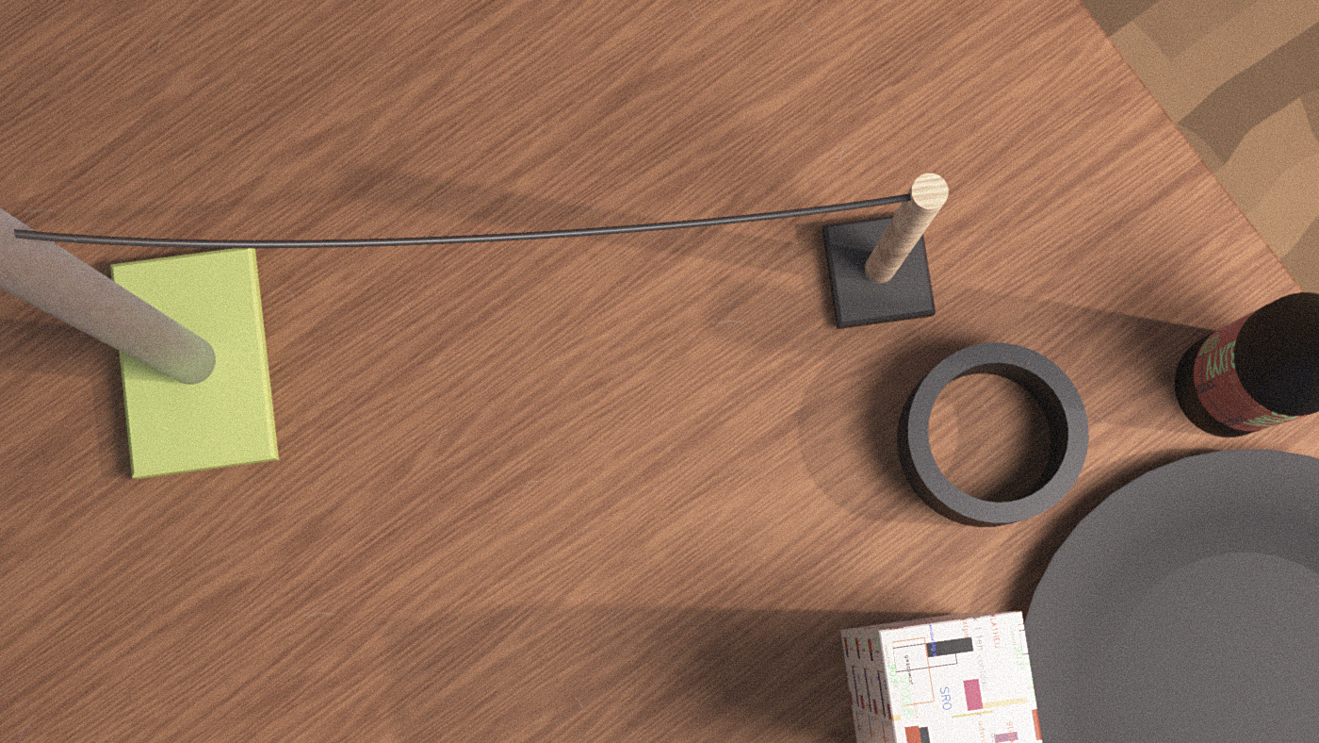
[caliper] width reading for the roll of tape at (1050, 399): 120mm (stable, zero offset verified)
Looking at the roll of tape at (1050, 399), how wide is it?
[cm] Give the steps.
Actual size ≈ 12.0 cm (your figure)
There's nothing to calculate: the width is 12.0 cm.
